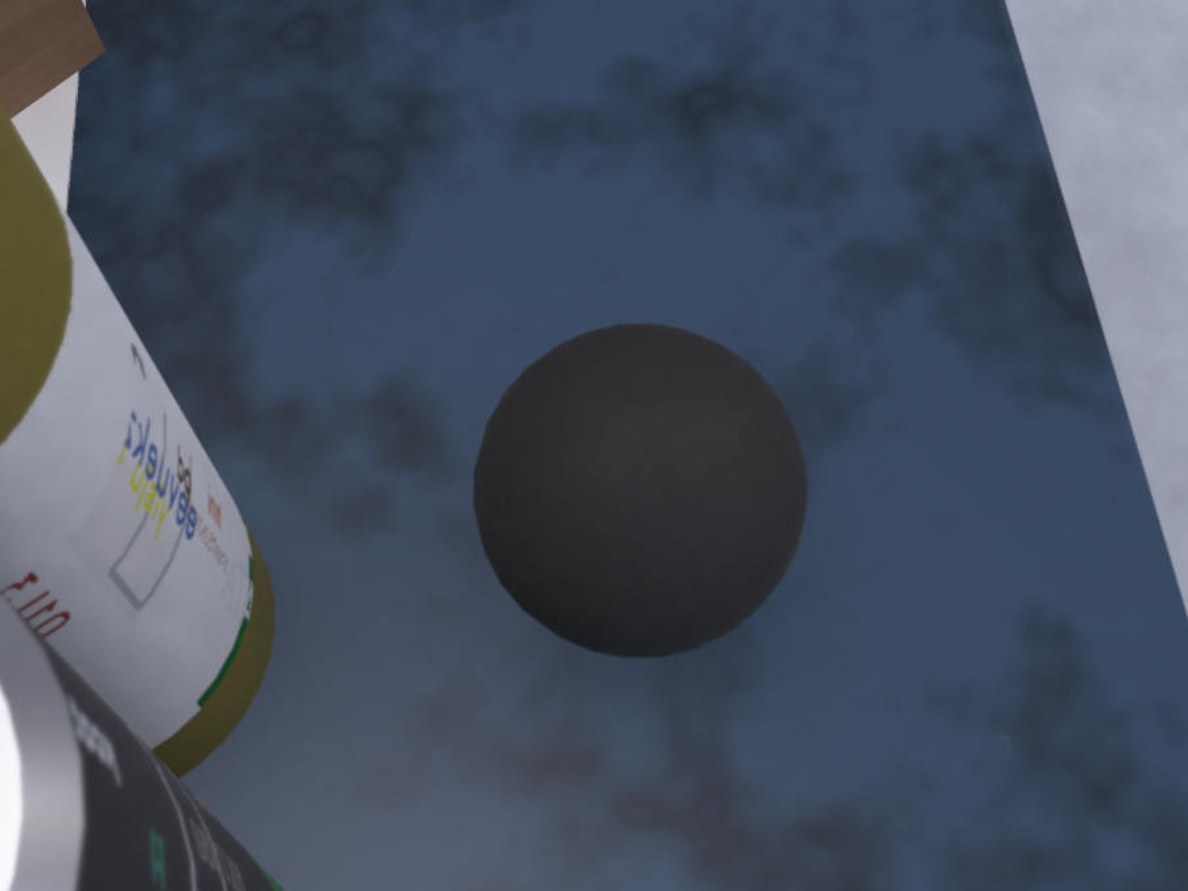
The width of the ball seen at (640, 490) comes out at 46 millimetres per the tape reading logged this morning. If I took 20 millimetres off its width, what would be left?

26 millimetres

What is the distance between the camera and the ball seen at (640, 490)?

250 millimetres

